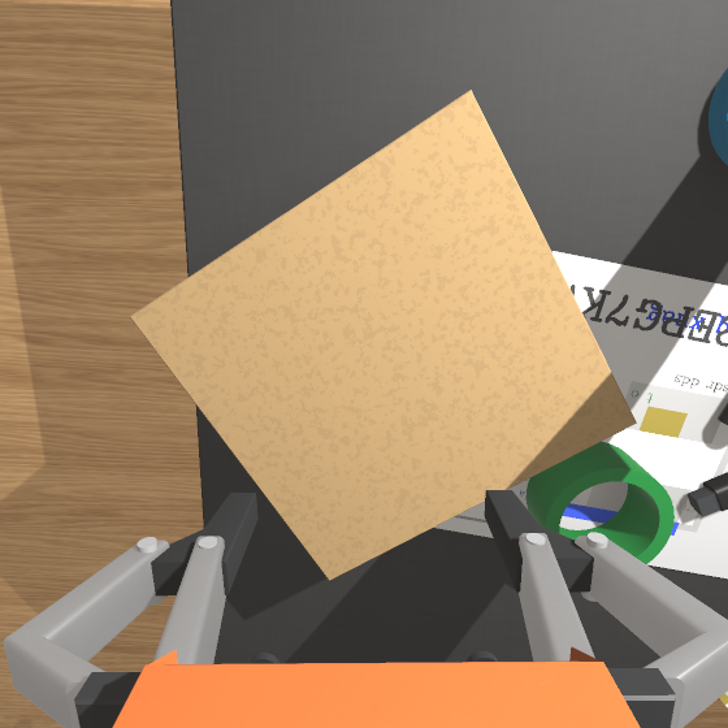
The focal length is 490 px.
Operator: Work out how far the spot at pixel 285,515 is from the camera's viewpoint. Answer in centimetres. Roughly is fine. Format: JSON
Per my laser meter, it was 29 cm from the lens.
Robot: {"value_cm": 29}
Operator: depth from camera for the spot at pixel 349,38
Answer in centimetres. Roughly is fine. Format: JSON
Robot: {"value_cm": 30}
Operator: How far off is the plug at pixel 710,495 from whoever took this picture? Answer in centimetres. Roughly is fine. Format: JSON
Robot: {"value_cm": 37}
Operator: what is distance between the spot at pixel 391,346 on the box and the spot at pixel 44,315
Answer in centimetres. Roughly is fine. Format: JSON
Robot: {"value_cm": 96}
